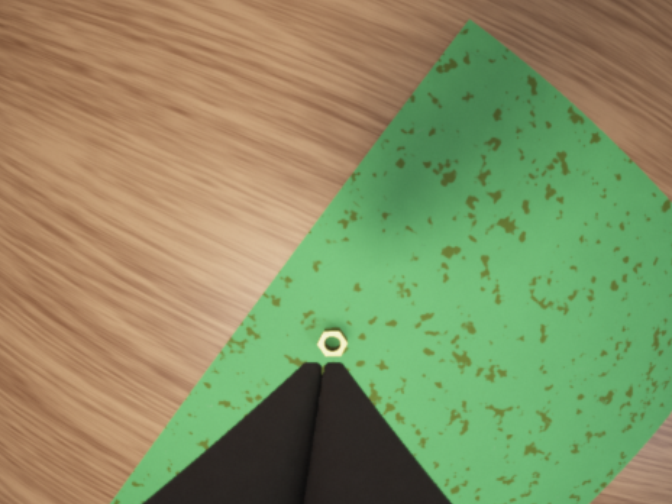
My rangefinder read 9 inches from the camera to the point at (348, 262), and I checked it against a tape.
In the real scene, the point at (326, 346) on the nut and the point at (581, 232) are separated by 6 inches, point to point.
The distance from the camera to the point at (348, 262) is 9 inches.
